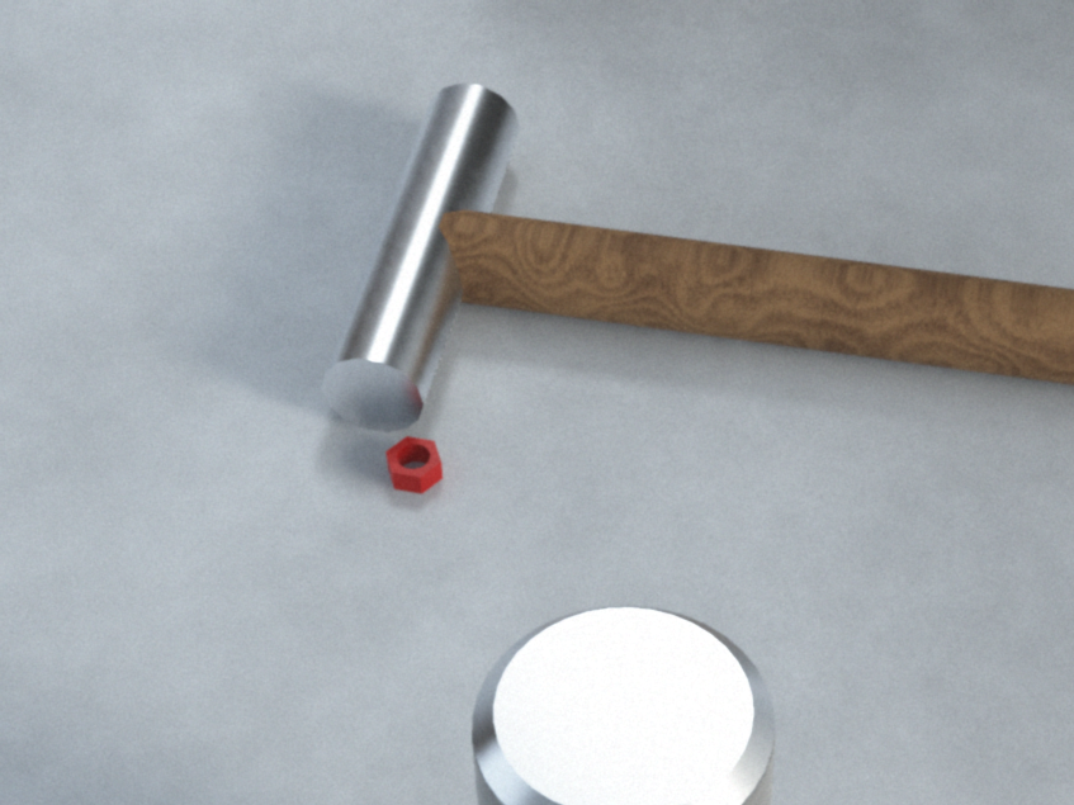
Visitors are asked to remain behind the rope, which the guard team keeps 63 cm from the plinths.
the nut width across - 1.3 cm.
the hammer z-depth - 68.5 cm.
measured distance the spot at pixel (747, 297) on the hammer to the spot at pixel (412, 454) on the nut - 9.6 cm.
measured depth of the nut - 67.4 cm.
